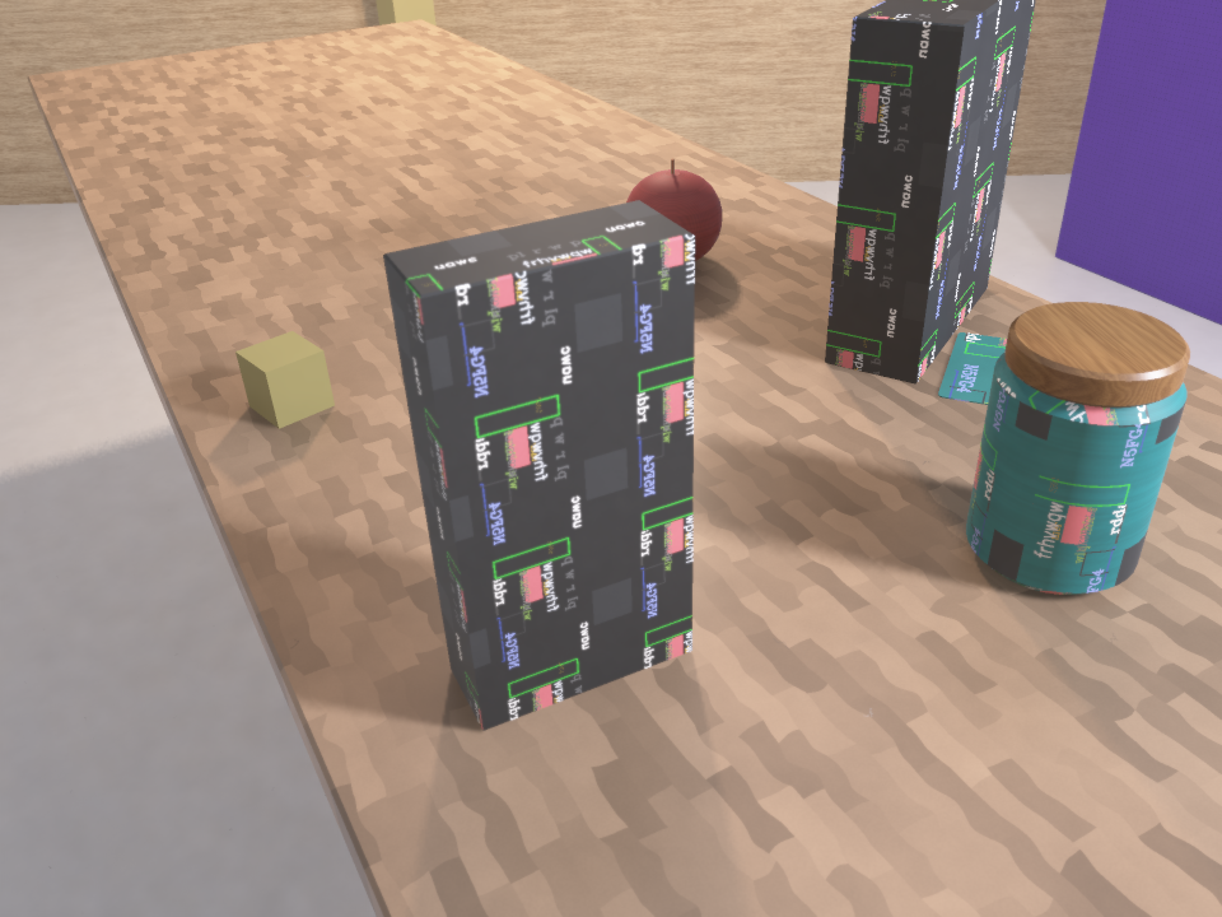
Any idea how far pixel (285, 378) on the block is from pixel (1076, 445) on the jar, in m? 0.411 m.
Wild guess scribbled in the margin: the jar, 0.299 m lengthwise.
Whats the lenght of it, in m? 0.124 m.
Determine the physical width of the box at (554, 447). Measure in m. 0.098 m.
